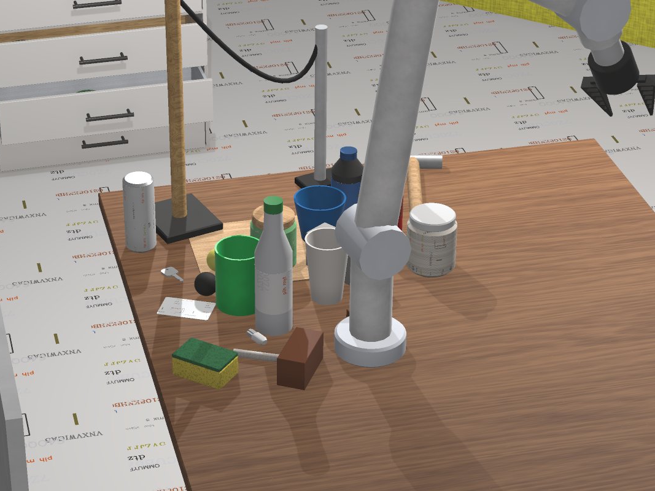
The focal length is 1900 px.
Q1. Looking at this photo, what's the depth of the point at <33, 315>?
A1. About 4.57 m.

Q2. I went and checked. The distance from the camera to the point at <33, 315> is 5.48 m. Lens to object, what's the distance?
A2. 5.48 m.

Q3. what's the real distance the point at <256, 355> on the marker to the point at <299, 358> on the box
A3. 0.13 m

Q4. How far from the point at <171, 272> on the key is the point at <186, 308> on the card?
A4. I get 0.14 m.

